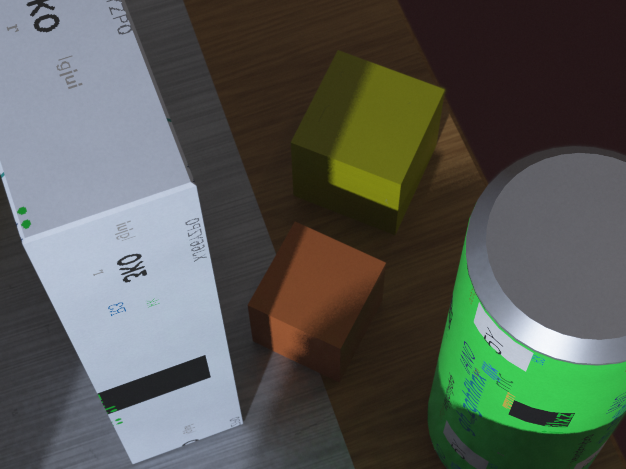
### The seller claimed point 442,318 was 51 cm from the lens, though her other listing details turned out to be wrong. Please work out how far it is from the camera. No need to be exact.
Roughly 43 cm.

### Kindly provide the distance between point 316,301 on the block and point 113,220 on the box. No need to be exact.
Roughly 14 cm.

